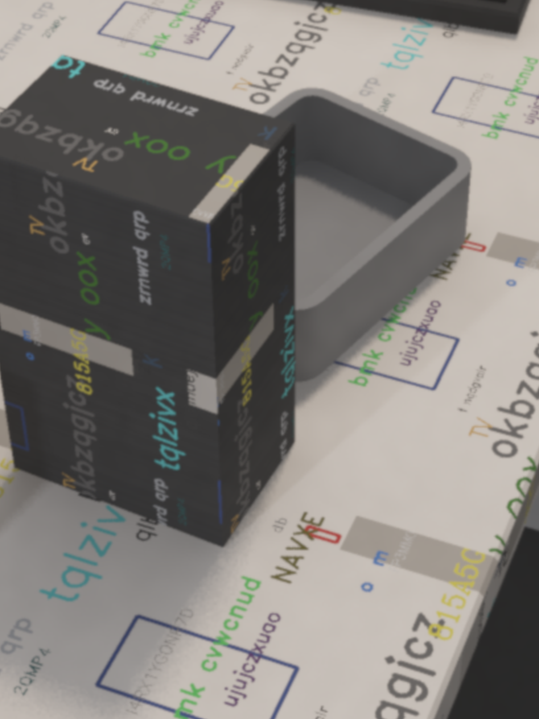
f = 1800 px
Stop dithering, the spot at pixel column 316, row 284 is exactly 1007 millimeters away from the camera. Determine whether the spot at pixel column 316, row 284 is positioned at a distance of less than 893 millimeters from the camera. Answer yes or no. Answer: No.
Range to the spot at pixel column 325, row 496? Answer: 898 millimeters.
